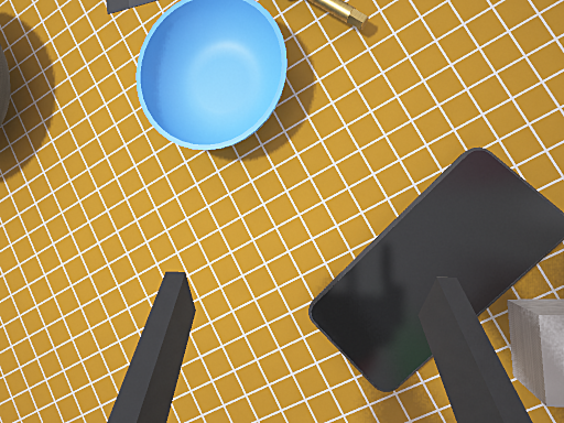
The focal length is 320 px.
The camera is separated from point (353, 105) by 20 centimetres.
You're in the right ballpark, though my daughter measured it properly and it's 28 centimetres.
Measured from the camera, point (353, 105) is 28 centimetres away.
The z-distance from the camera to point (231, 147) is 30.1 centimetres.
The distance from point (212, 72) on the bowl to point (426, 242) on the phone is 24.7 centimetres.
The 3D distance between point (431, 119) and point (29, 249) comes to 42.6 centimetres.
